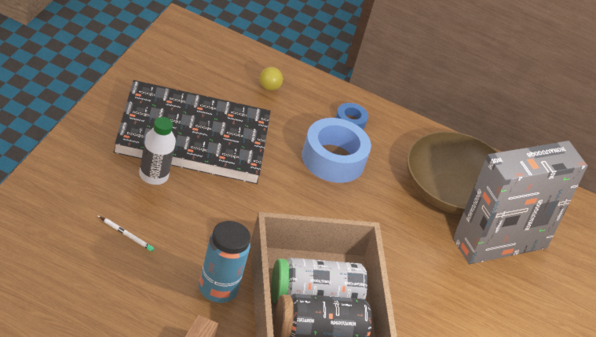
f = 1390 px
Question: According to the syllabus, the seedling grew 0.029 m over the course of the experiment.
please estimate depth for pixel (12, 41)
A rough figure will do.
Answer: 3.7 m

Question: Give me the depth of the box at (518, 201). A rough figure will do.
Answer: 2.3 m

